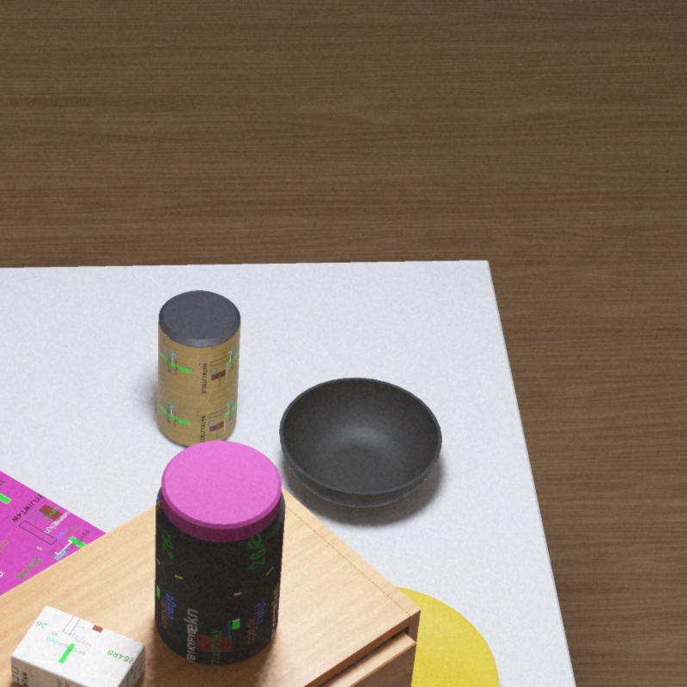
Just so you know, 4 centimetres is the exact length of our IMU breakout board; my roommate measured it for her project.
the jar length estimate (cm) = 14
